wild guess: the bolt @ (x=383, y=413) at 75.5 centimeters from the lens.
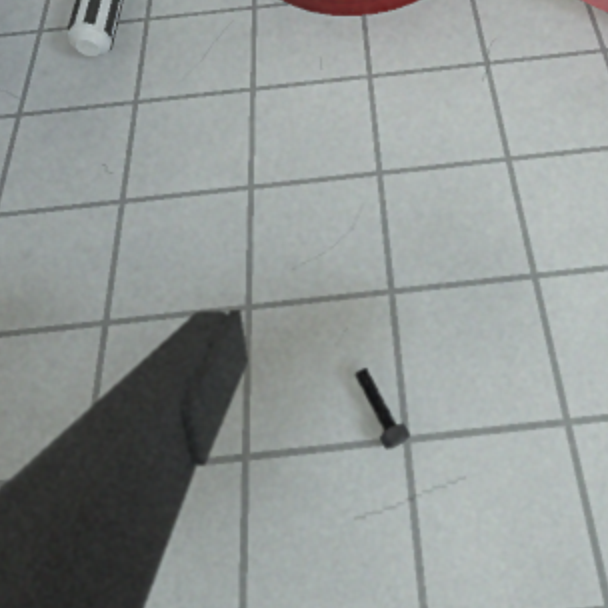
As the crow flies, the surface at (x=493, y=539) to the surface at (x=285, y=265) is 9.3 centimeters.
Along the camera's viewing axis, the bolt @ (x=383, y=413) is 15.6 centimeters out.
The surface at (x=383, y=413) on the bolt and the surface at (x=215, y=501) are 4.7 centimeters apart.
